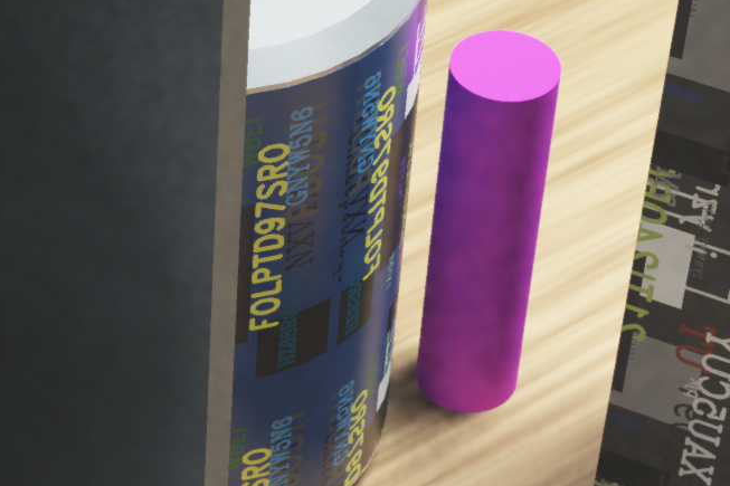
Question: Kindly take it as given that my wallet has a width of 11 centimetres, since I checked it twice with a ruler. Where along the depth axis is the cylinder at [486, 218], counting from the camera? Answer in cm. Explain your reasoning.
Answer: Real size ≈ 1.8 cm
Endpoints: (432, 214), (538, 228)
Size in the image = √((538 - 432)² + (228 - 214)²) = 107 px
Focal length ≈ 2910 px
Depth = focal length × real size / size in the image = 2910 × 1.8 / 107 = 49.0 cm
